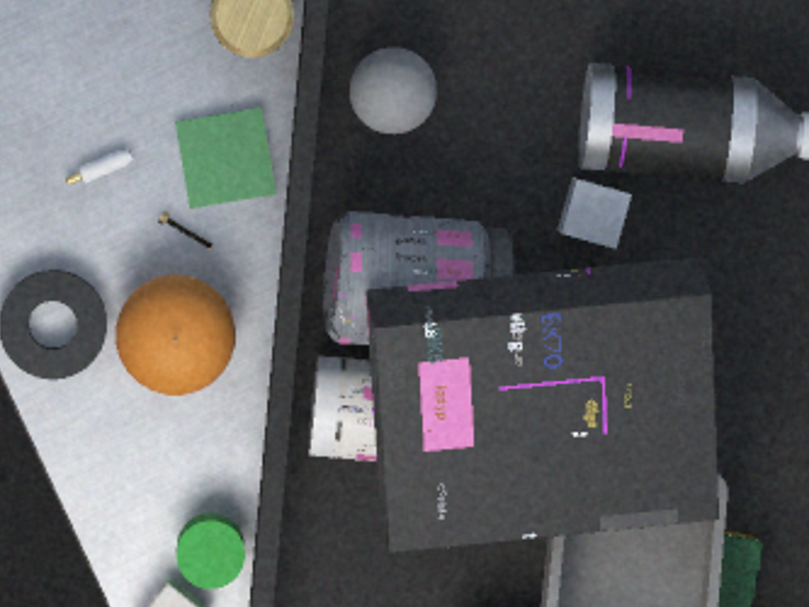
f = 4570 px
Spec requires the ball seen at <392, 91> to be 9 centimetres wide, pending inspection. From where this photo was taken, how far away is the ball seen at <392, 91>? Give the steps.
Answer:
Physical size ≈ 5.5 cm
Edge pixels: (351, 89), (436, 89)
Apparent size = 436 − 351 = 85 px
Distance from the camera = focal length × physical size ÷ apparent size = 4570 × 5.5 ÷ 85 = 295.7 cm
